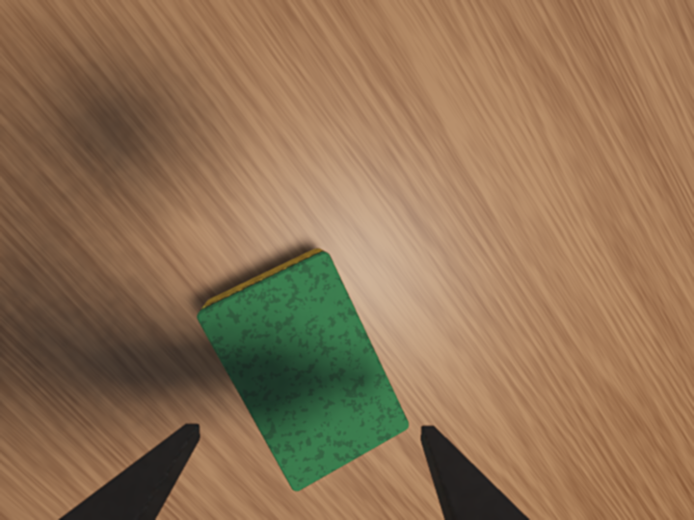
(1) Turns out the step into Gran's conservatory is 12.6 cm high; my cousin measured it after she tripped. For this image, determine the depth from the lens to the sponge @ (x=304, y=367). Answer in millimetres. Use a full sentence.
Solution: The camera depth at the sponge @ (x=304, y=367) is 174 millimetres.
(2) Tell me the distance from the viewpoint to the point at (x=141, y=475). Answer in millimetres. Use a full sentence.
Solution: Relative to the camera, the point at (x=141, y=475) sits at a depth of 112 millimetres.
